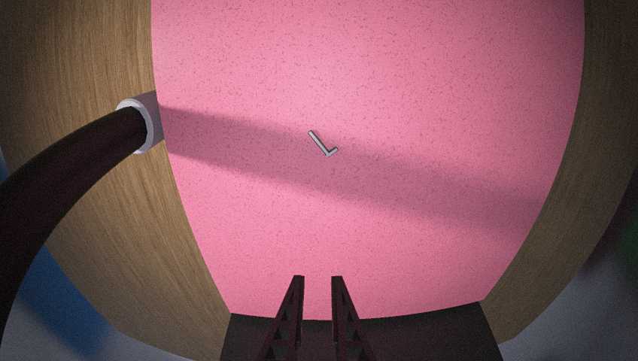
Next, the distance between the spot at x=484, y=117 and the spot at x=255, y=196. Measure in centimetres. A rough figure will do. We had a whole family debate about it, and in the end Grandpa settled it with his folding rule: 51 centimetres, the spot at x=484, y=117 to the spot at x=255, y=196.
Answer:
51
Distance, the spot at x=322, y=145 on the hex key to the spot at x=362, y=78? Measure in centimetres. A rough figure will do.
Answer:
14
